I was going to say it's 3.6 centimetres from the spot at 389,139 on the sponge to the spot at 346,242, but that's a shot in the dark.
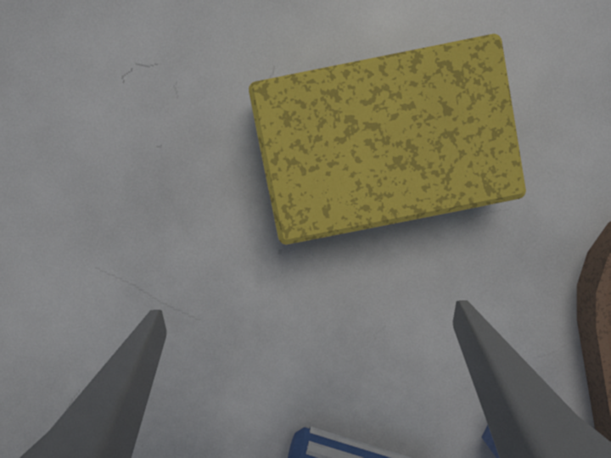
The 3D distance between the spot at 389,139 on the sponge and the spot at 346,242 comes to 5 centimetres.
